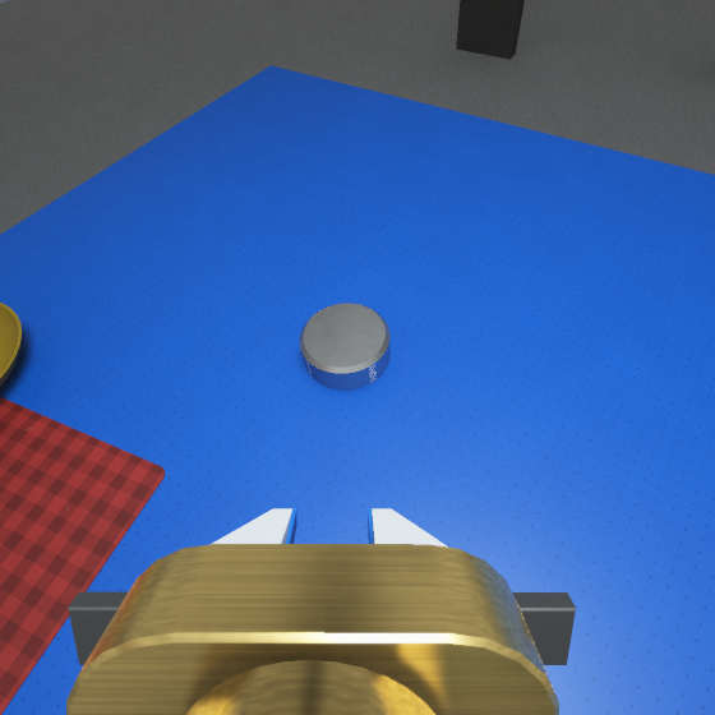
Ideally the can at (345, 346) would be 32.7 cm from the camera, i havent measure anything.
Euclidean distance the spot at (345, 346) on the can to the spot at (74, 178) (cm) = 232.7
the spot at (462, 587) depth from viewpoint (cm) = 10
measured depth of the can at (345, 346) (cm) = 43.7
